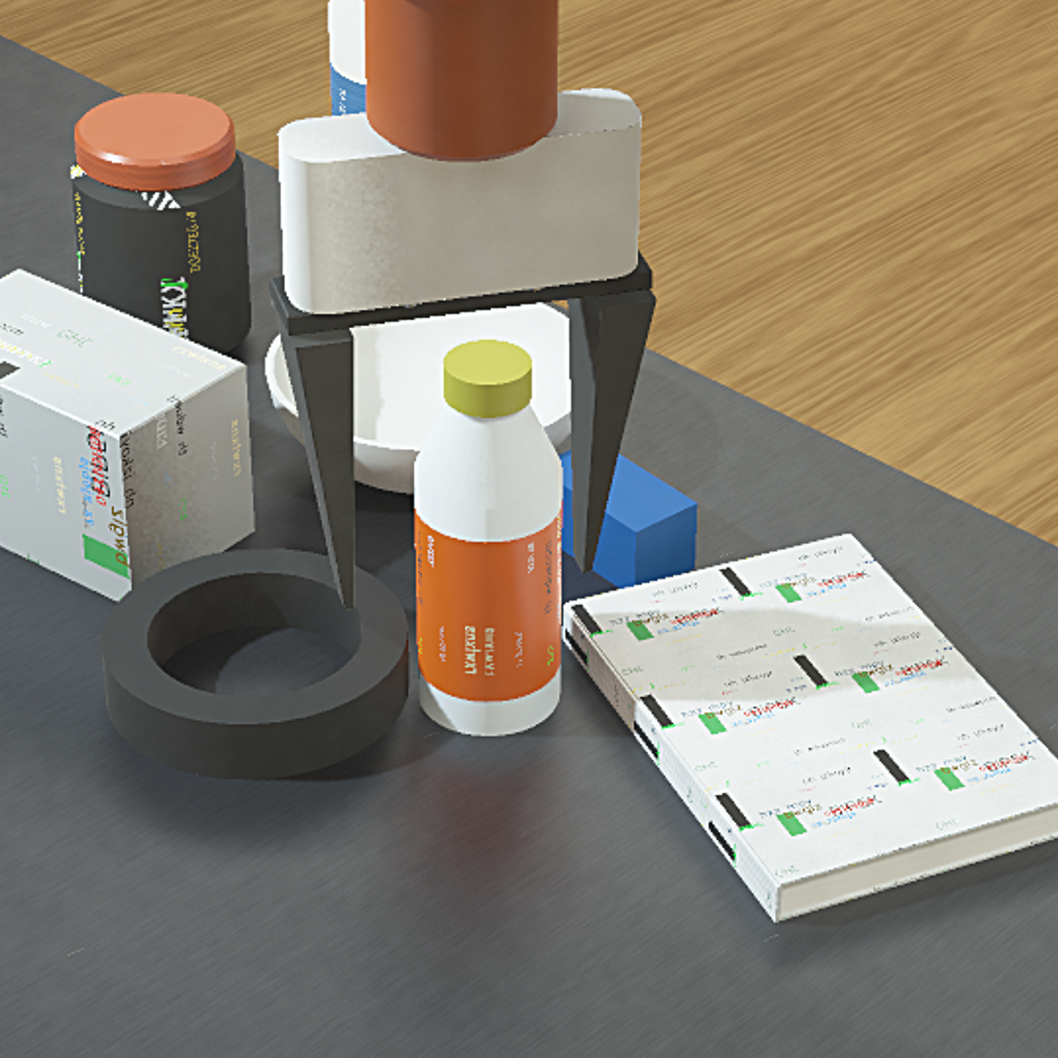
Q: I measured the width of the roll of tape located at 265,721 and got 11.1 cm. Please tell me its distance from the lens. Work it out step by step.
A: Physical size ≈ 11.1 cm (your figure)
Opposite edges: (105, 669), (407, 657)
Apparent size = √((407 − 105)² + (669 − 657)²) = 302 px
Focal length ≈ 3160 px
Depth = focal length × physical size / apparent size = 3160 × 11.1 / 302 = 116.1 cm
